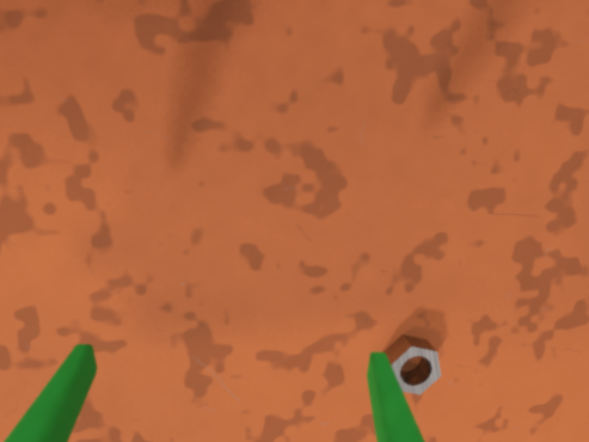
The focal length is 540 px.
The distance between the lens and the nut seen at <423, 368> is 0.144 m.
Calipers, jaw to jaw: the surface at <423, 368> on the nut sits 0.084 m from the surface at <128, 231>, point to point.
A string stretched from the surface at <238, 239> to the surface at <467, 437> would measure 0.091 m.
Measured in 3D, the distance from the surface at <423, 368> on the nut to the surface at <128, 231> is 0.084 m.
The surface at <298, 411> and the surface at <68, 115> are 0.093 m apart.
